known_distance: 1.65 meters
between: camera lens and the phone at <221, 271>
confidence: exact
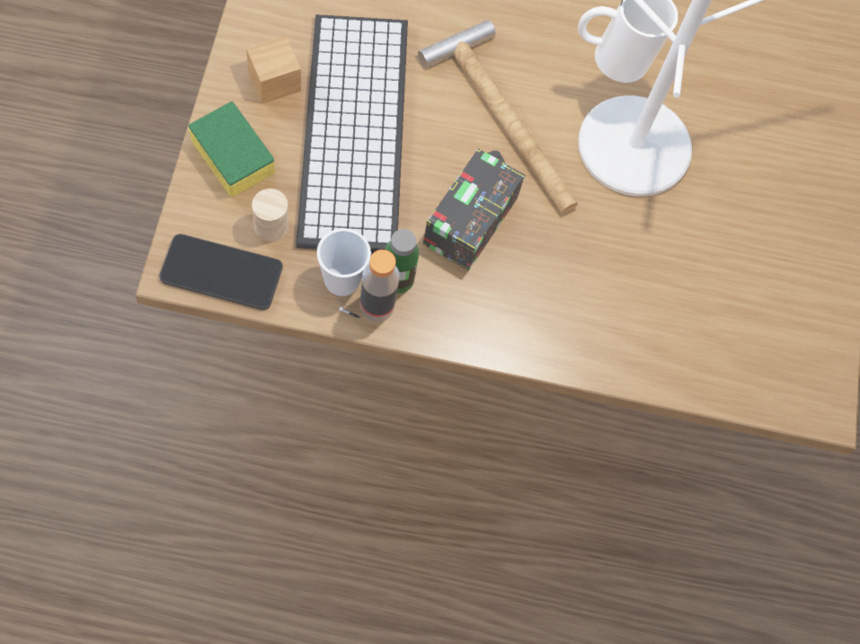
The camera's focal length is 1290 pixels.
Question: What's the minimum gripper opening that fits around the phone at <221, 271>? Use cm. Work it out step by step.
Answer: Distance = 165.0 cm, as given
Edge pixels: (214, 296), (227, 246)
Apparent size = √((227 - 214)² + (296 - 246)²) = 52 px
Real size = distance × apparent size / focal length = 165.0 × 52 / 1290 = 6.7 cm
